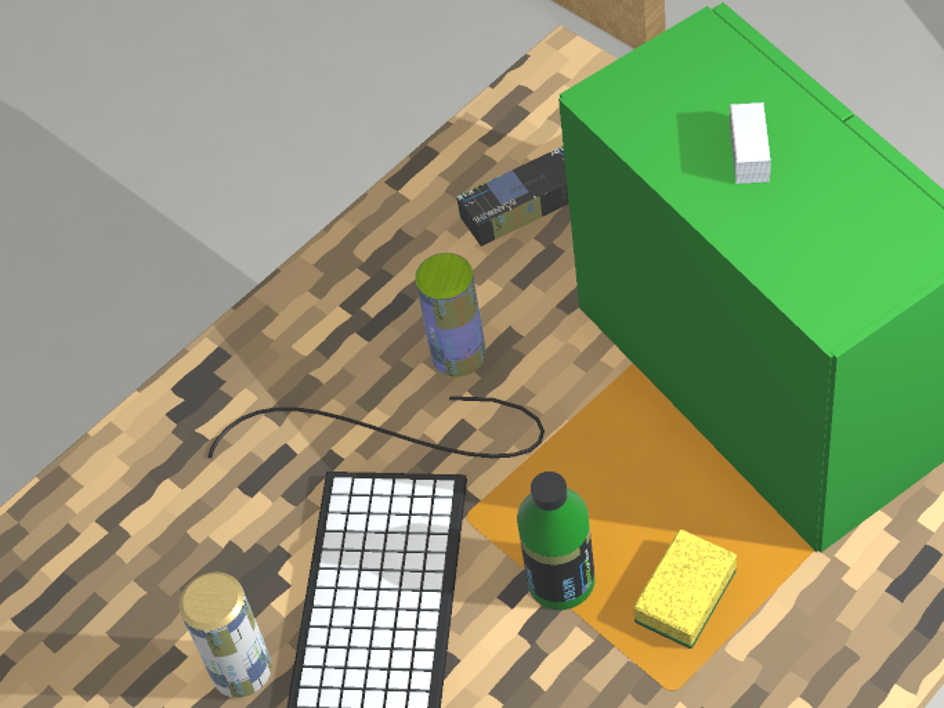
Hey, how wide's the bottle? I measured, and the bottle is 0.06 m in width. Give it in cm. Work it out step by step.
Physical size ≈ 6.0 cm (given)
Answer: 6.0 cm
